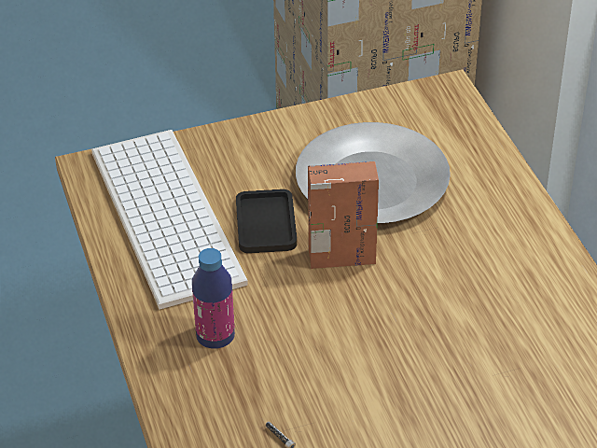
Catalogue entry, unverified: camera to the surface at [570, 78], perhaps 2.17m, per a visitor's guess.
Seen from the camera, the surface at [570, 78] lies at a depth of 3.12m.
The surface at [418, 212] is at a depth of 2.18m.
